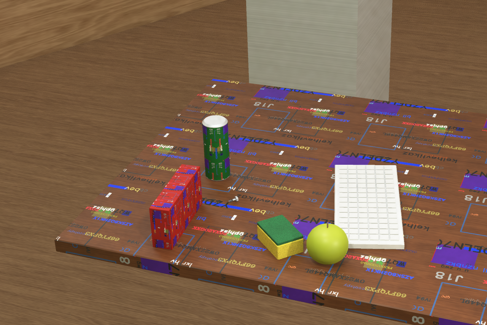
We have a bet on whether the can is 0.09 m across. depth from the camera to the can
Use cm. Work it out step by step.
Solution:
Real size ≈ 5.2 cm
Edge pixels: (203, 149), (229, 147)
Size in pixels = √((229 − 203)² + (149 − 147)²) = 26 px
Focal length ≈ 990 px
Distance = focal length × real size / size in pixels = 990 × 5.2 / 26 = 198.0 cm
